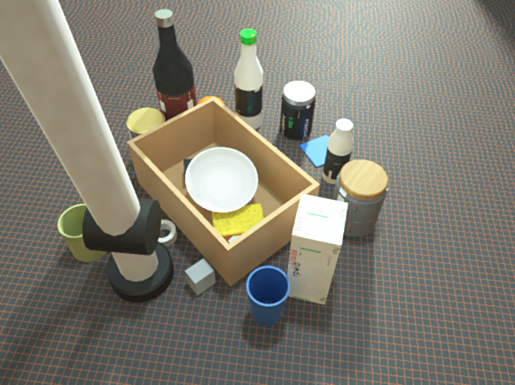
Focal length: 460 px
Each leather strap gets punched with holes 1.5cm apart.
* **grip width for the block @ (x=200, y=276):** 4.7cm
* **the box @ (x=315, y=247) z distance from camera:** 64.7cm
